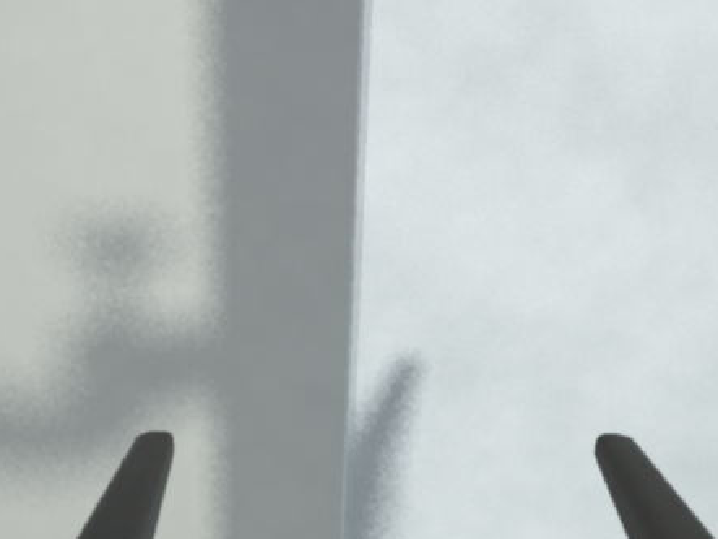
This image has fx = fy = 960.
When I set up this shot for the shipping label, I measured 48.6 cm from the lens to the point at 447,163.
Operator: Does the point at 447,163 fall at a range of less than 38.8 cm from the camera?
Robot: nope
